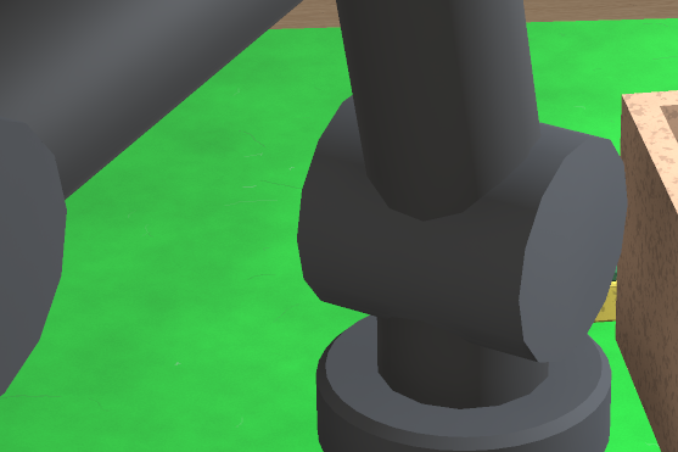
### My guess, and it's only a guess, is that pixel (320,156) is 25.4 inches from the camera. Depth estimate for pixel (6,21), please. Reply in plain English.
It's about 40.4 inches away.

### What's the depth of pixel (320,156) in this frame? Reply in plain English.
Roughly 52.3 inches from the viewpoint.

